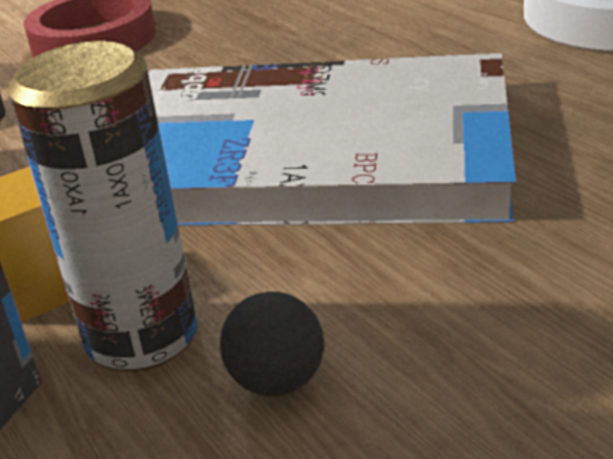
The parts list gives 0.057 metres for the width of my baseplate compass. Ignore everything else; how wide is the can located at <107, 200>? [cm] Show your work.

Distance from the camera ≈ 37.0 cm
Edge pixels: (47, 224), (170, 189)
Size in the image = √((170 - 47)² + (224 - 189)²) = 128 px
Focal length ≈ 930 px
Real size = distance from the camera · size in the image / focal length = 37.0 · 128 / 930 = 5.1 cm
